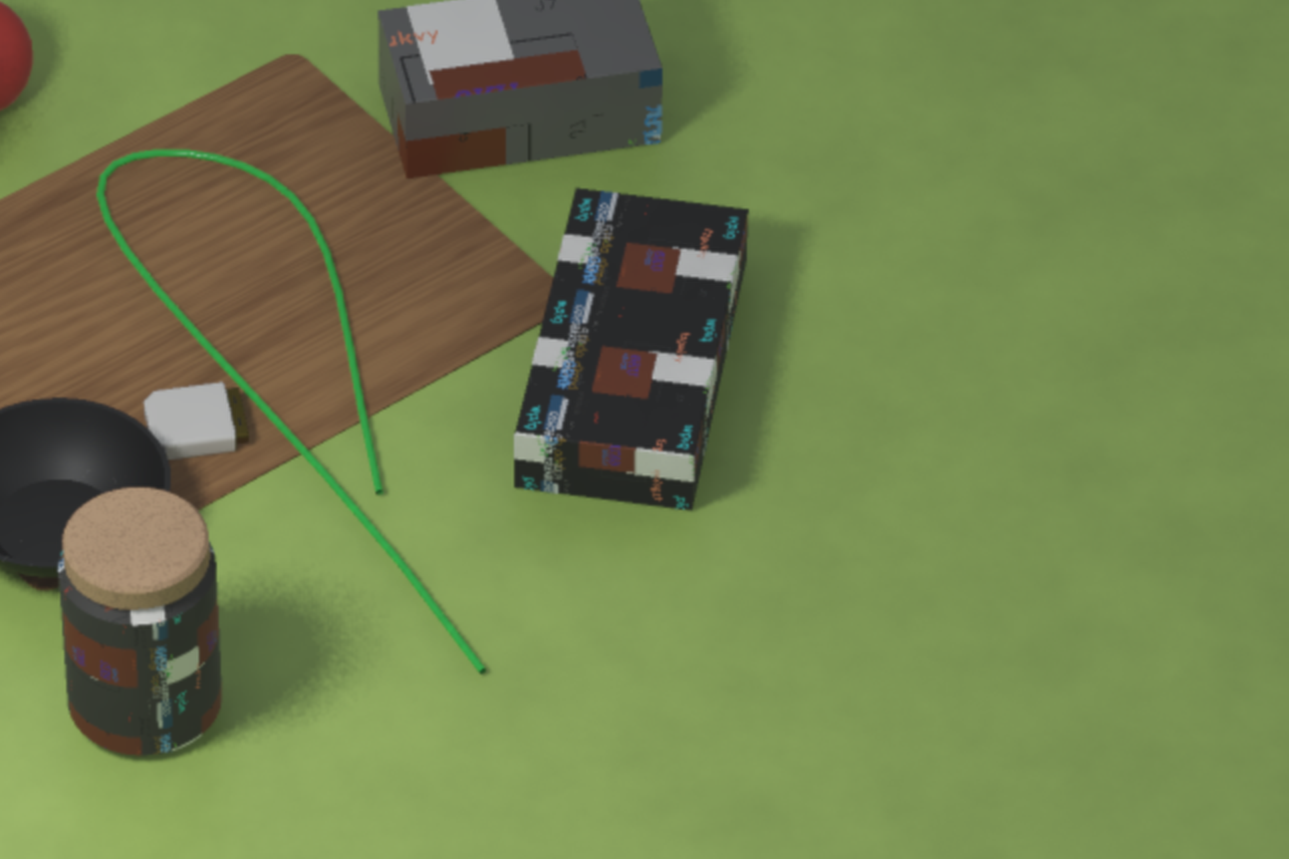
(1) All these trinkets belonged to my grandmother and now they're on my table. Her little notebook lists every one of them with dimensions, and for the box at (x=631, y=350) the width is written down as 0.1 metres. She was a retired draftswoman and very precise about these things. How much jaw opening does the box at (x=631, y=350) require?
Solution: 0.1 metres
